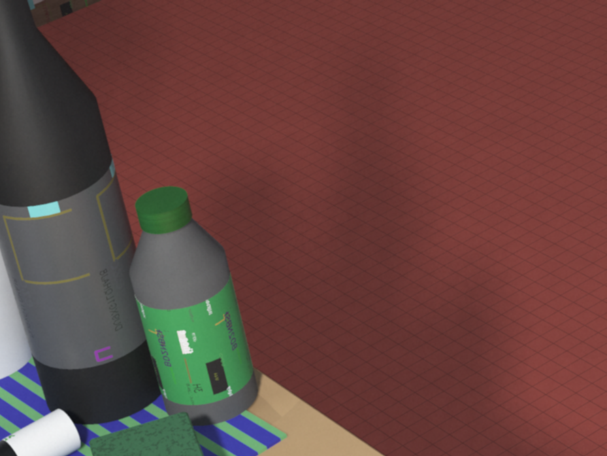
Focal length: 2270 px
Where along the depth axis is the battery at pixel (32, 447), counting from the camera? 4.2 ft.
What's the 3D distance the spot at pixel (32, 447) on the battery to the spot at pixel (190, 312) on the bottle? 0.4 ft.
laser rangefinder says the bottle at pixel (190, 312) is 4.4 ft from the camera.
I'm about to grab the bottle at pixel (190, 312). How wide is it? 0.2 ft.
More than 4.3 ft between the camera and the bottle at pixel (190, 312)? Yes.
